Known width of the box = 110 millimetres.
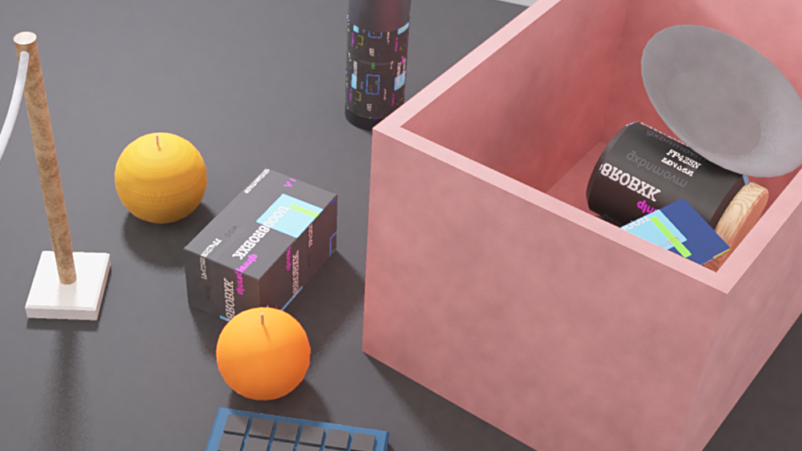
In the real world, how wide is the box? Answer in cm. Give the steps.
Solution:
Actual size ~ 11.0 cm (from the question)
No estimate is needed, so the answer is 11.0 cm.
